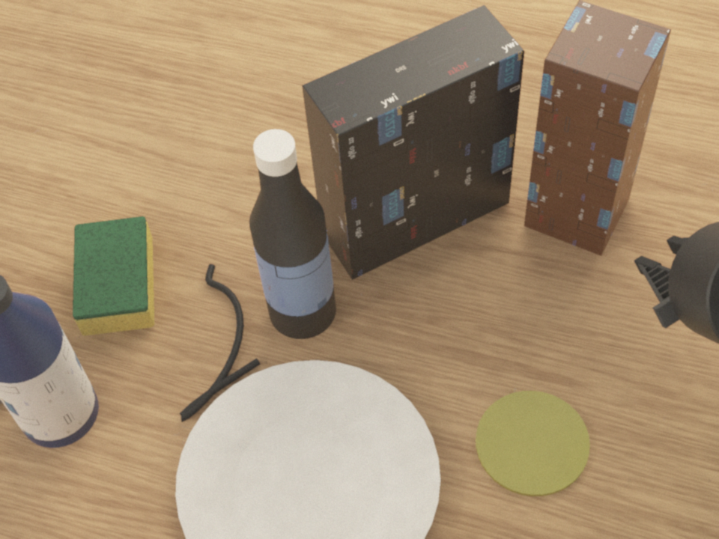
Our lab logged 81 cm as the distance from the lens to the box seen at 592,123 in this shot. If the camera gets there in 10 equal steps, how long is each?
8.1 cm
